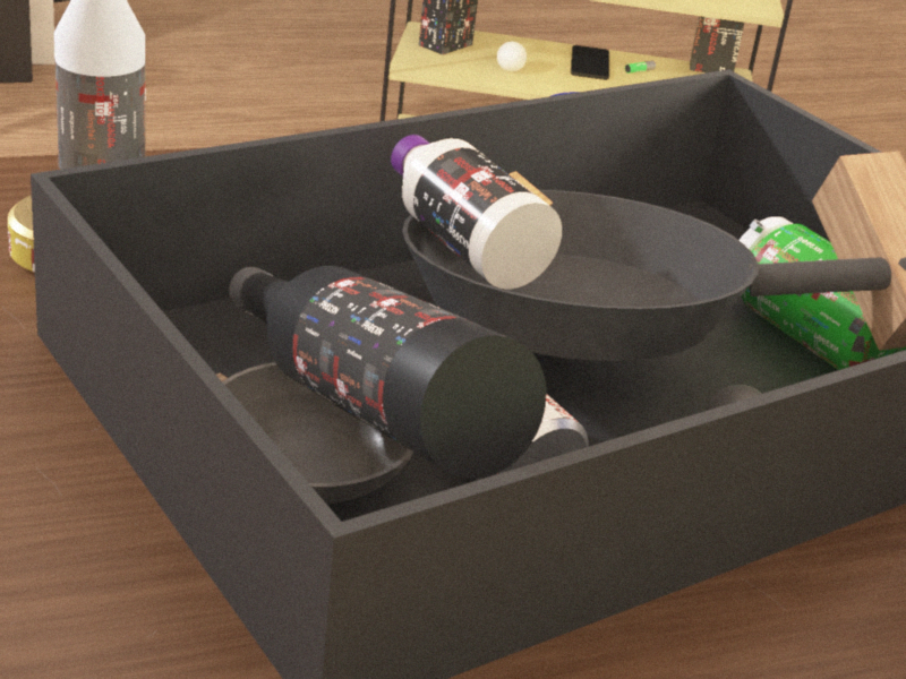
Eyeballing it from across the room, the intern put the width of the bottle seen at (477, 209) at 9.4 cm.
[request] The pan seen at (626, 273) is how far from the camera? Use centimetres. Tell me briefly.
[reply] 107.4 cm.
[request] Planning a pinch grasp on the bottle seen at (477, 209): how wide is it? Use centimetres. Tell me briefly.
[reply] About 6.1 cm across.
